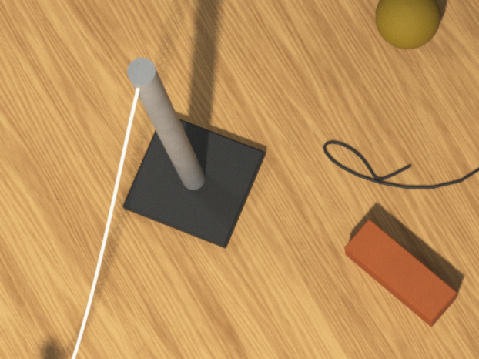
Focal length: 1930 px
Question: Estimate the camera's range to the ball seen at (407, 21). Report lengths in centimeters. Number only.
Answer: 194

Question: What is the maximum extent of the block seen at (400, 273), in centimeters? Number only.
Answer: 12

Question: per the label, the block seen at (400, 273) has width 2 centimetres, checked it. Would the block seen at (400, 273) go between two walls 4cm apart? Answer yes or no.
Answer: Yes

